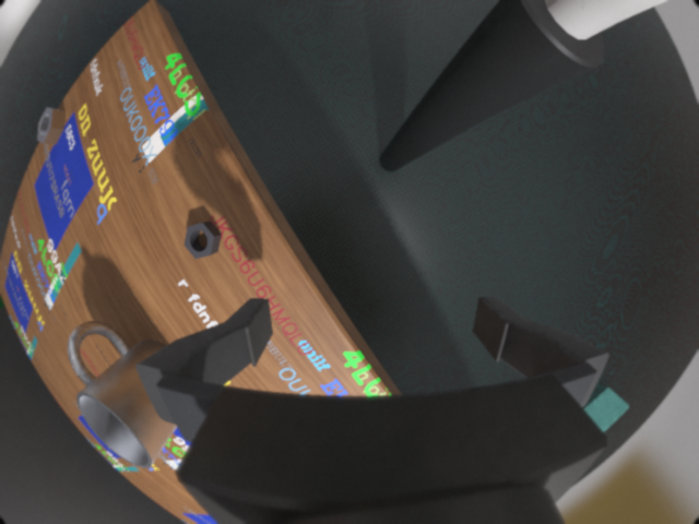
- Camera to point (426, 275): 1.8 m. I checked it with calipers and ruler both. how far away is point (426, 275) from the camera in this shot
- The z-distance from the camera to point (426, 275) is 1.8 m.
